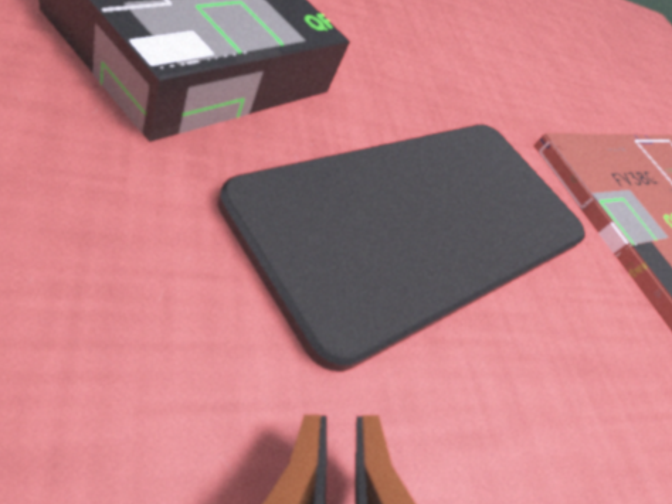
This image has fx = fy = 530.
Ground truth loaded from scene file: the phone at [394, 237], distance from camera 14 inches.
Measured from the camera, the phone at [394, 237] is 14 inches away.
